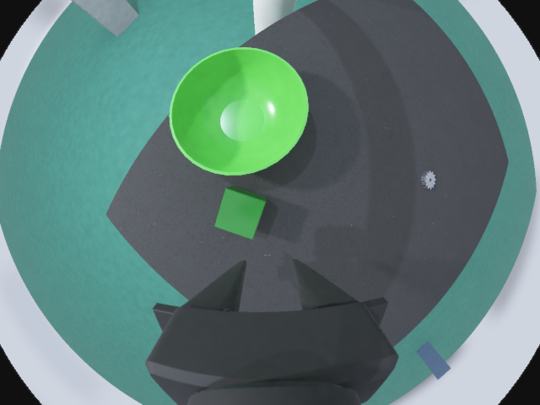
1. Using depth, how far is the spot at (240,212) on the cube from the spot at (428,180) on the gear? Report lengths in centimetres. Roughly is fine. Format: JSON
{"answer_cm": 31}
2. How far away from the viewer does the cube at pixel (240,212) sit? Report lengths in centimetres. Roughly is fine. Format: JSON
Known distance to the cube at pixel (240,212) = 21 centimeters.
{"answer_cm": 21}
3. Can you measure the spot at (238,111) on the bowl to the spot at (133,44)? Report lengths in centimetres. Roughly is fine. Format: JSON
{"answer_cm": 143}
